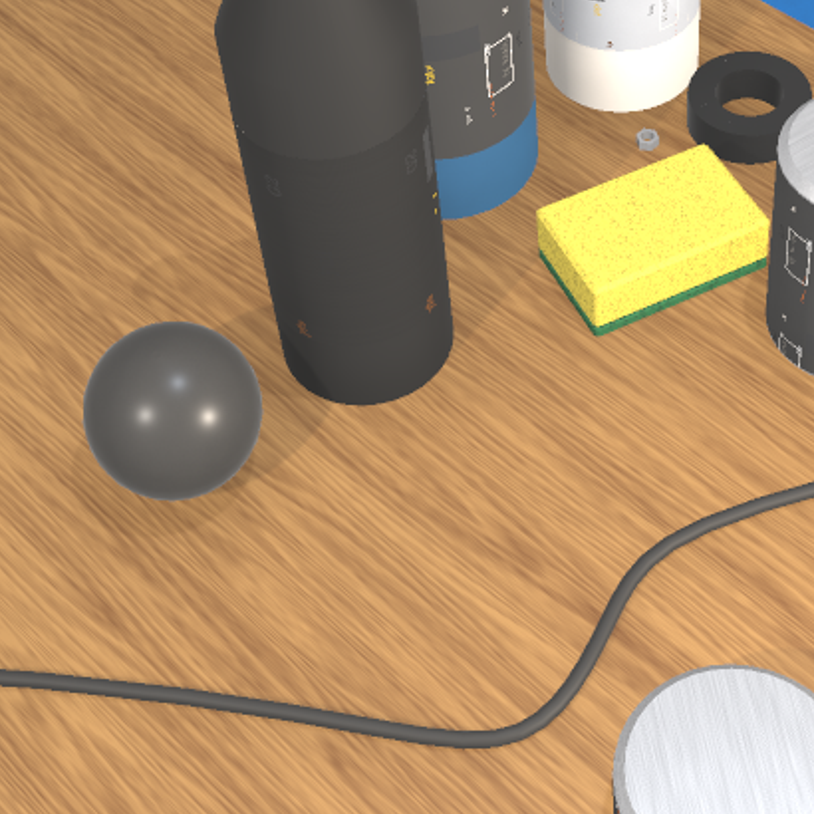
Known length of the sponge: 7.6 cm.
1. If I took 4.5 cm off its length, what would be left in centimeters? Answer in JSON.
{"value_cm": 3.1}
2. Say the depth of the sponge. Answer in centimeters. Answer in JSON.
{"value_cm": 67.2}
